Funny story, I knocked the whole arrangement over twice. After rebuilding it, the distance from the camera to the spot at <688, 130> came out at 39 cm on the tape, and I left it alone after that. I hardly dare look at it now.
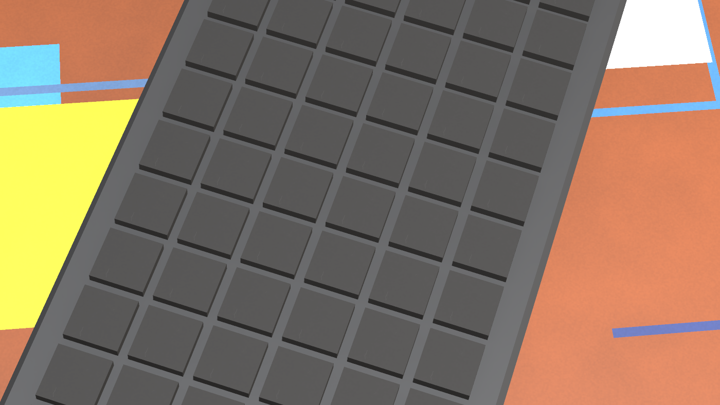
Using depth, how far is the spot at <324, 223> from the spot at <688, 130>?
8.7 cm

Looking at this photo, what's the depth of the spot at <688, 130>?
39 cm

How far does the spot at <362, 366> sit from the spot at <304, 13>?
8.4 cm

